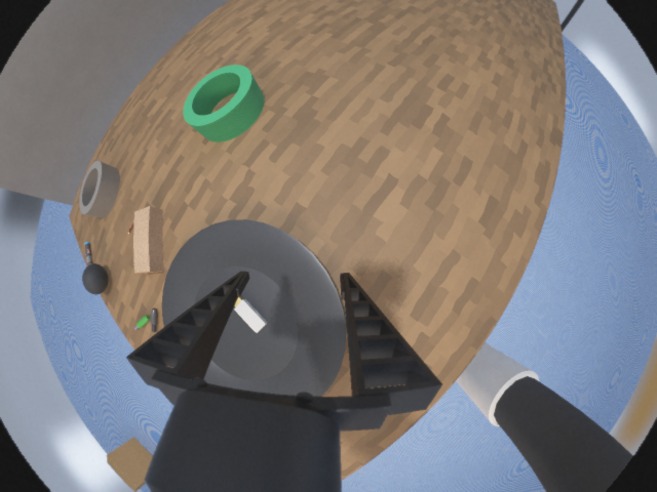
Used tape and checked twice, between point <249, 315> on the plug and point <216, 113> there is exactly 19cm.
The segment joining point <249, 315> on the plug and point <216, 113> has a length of 19cm.
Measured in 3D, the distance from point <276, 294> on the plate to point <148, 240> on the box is 15.3cm.
